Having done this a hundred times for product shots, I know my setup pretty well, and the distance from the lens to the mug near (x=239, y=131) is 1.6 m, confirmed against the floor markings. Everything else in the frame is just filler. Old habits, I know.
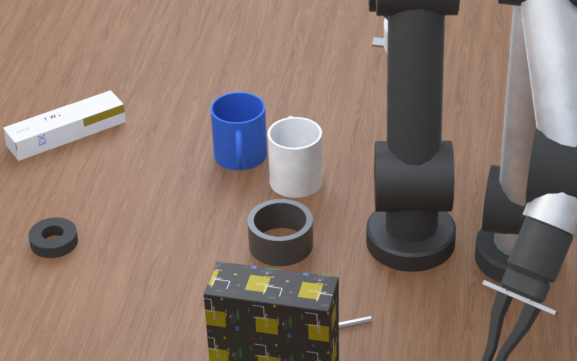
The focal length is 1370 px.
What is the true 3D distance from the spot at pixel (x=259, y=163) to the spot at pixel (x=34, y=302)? It comes to 0.33 m.
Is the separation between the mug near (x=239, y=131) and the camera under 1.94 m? Yes
